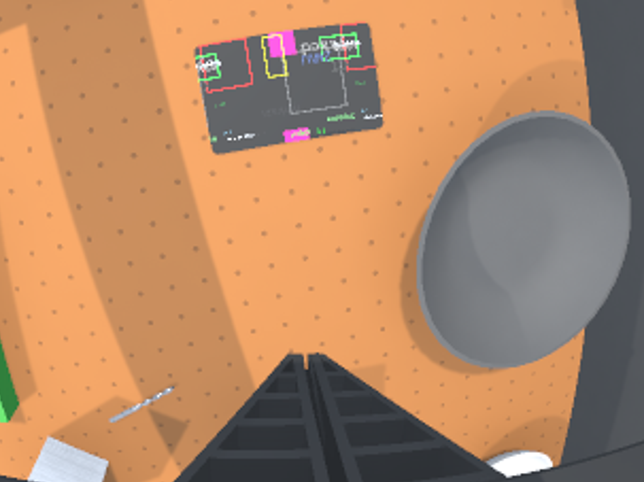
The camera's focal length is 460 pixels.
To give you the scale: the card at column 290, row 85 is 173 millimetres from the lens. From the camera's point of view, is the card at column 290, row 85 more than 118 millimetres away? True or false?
true
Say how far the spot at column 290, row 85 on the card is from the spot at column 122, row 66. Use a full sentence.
The straight-line distance between the spot at column 290, row 85 on the card and the spot at column 122, row 66 is 67 millimetres.
